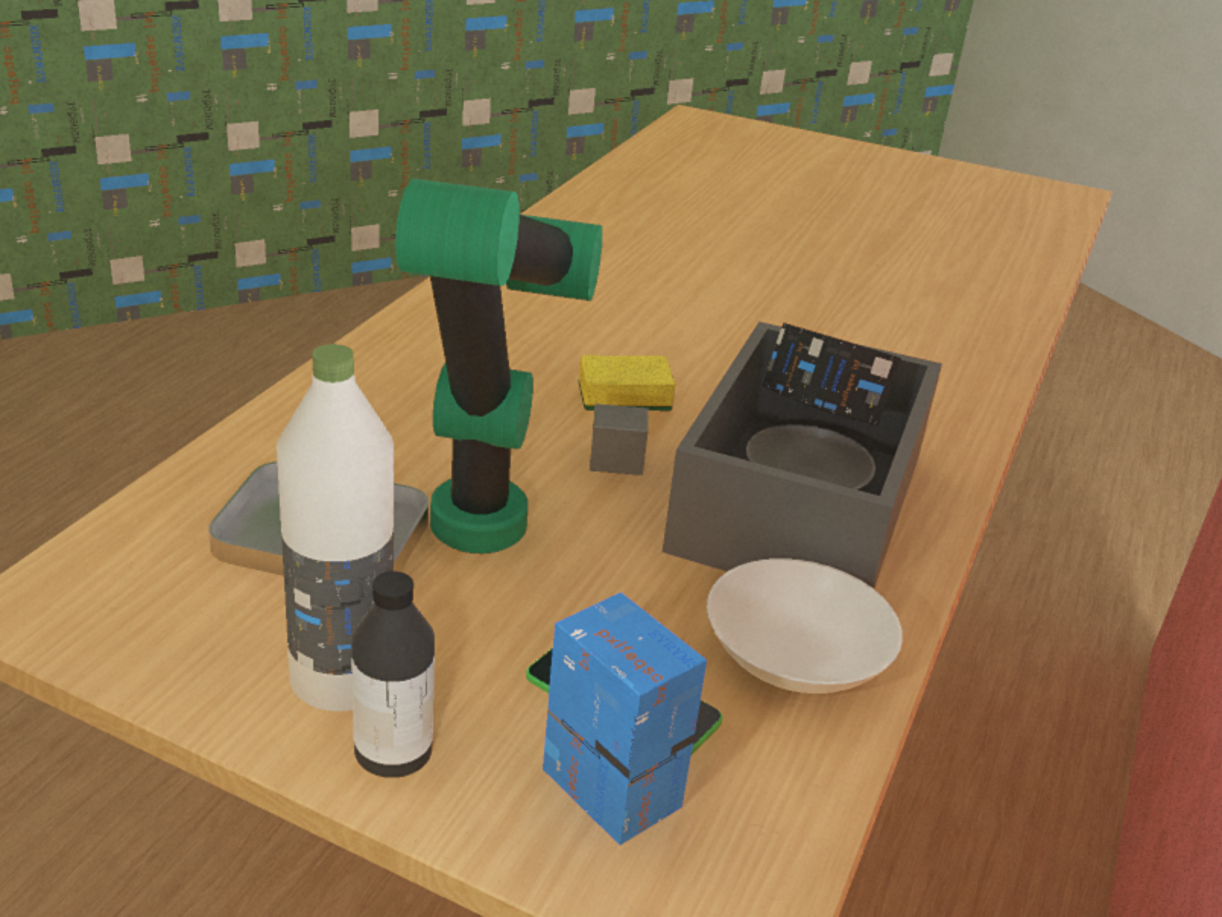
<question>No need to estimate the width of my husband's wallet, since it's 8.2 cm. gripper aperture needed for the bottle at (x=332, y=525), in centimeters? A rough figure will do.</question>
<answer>8</answer>
